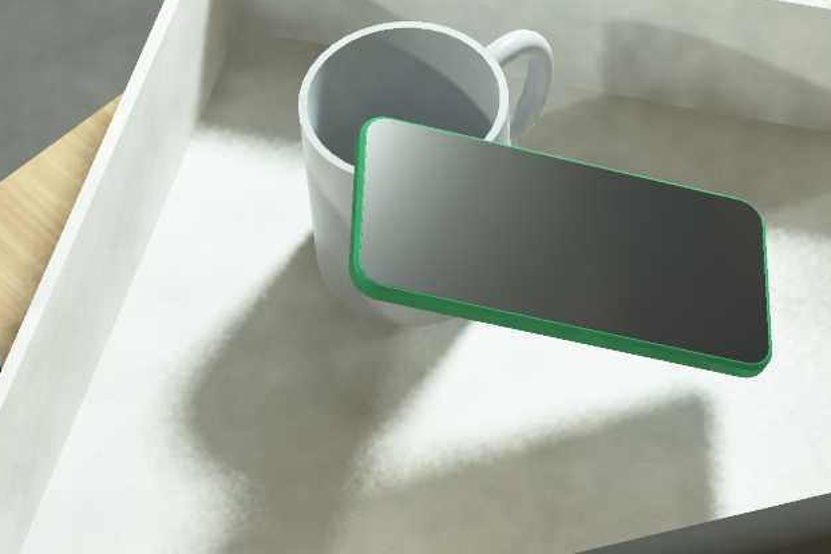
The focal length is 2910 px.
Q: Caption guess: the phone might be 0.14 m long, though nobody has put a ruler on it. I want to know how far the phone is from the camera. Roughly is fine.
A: 1.01 m.
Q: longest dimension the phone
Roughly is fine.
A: 0.15 m.
